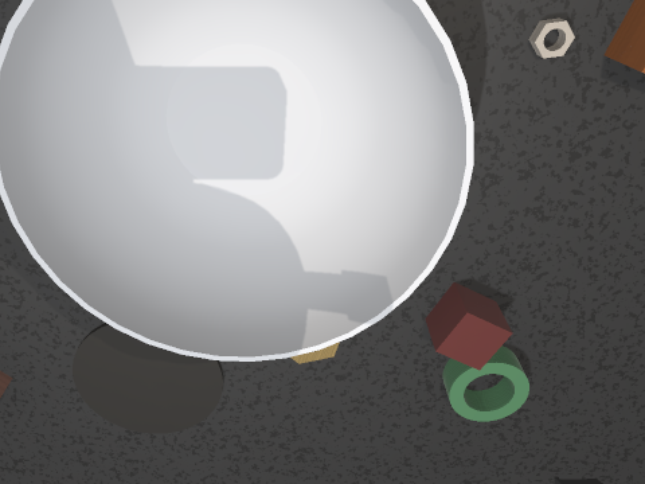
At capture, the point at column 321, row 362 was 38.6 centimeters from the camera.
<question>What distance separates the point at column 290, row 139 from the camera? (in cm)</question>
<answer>It's 30.6 centimeters away.</answer>
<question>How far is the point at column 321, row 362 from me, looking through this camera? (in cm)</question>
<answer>38.6 centimeters from the camera.</answer>
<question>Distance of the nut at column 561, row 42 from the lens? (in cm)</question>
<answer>That's 28.8 centimeters.</answer>
